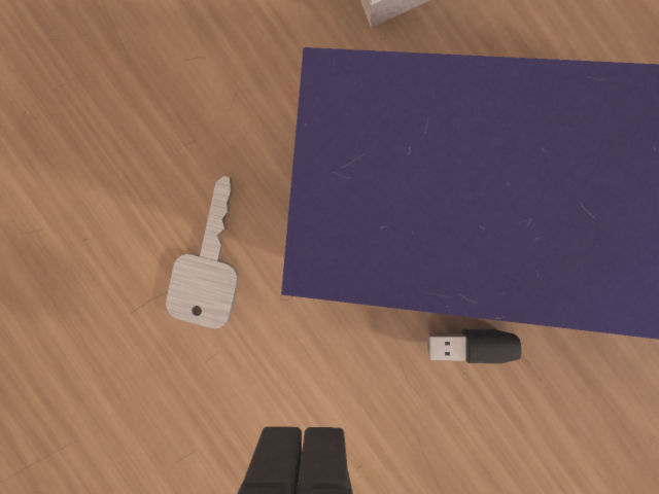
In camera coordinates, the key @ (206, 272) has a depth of 150 millimetres.
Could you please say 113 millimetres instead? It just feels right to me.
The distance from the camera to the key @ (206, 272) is 150 millimetres.
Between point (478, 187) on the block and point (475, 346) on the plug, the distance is 65 millimetres.
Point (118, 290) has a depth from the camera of 158 millimetres.
